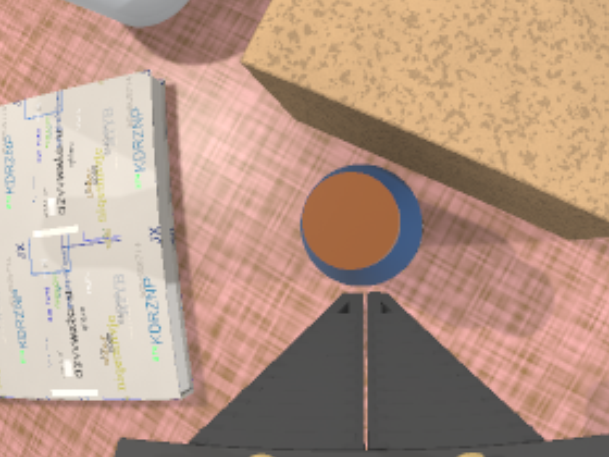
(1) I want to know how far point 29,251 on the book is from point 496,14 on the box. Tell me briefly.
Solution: ~0.26m
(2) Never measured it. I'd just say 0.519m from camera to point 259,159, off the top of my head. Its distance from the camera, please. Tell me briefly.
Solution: 0.292m or so.
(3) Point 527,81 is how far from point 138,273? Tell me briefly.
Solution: Straight line: 0.201m.
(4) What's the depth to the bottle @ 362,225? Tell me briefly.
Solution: Maybe 0.178m.
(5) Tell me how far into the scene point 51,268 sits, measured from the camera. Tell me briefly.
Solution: Around 0.294m.
